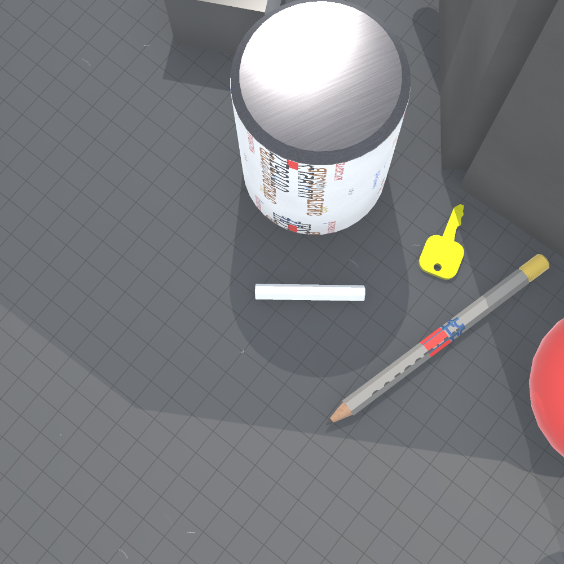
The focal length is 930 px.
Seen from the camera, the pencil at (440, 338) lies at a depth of 45.3 centimetres.
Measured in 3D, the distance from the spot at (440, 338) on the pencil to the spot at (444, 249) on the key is 4.7 centimetres.
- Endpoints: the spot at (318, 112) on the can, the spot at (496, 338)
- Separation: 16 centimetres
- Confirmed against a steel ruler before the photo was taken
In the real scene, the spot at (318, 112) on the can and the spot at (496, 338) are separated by 16 centimetres, point to point.
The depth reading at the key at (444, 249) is 46.8 centimetres.
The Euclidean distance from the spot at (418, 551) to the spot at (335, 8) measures 25 centimetres.
